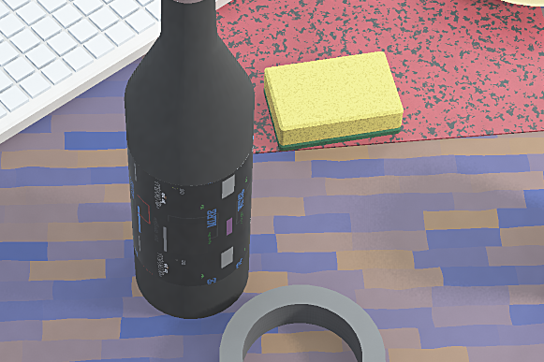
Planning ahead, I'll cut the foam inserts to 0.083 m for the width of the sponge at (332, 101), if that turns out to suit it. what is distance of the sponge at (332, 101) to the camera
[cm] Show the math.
Real size ~ 6.2 cm
Opposite edges: (327, 59), (339, 142)
Size in the image = sqrt((339 - 327)**2 + (142 - 59)**2) = 84 px
Focal length ~ 1680 px
Distance = focal length * real size / size in the image = 1680 * 6.2 / 84 = 124.0 cm
